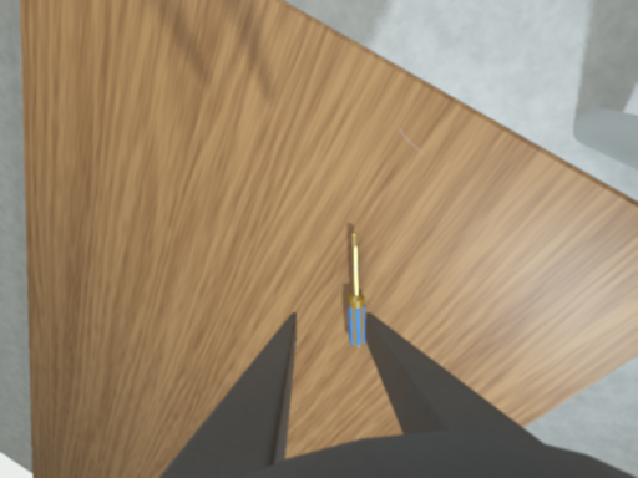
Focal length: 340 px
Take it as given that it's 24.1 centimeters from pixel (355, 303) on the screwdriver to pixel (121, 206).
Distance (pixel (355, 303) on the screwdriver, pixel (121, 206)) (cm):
24.1
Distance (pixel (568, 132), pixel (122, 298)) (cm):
105
